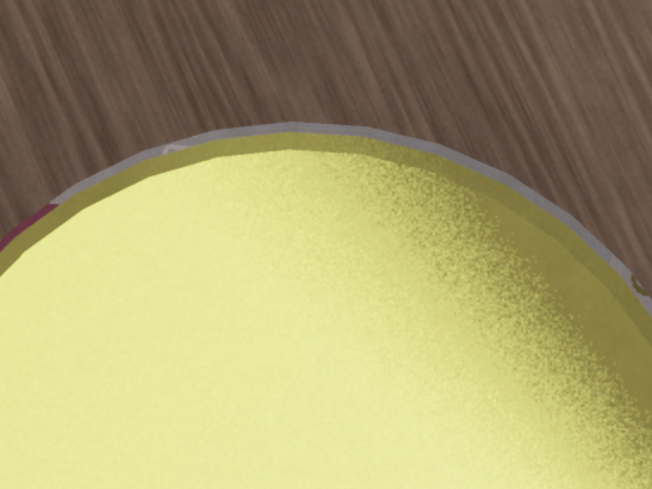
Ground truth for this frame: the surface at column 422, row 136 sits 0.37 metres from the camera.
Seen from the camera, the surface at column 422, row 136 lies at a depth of 0.37 metres.
